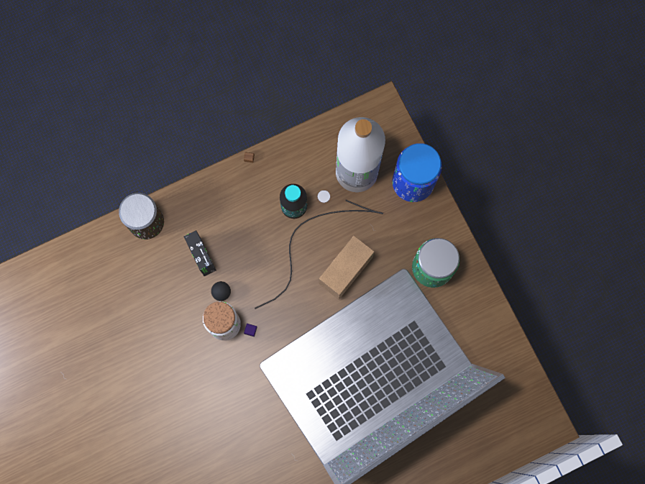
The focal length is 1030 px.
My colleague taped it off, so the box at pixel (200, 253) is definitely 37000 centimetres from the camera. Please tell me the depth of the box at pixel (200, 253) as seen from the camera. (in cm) 37000 centimetres can't be right. It looks like about 203 centimetres.
